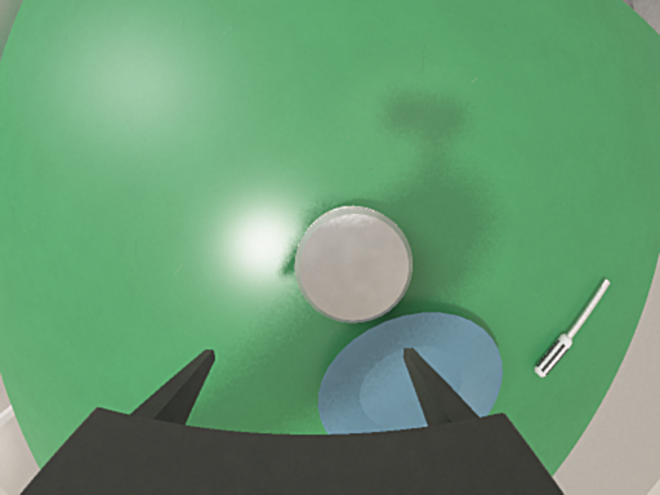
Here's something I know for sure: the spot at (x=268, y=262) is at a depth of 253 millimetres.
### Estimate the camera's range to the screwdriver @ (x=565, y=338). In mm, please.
Depth: 253 millimetres.

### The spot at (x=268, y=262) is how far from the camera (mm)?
The stated value is 253 millimetres.

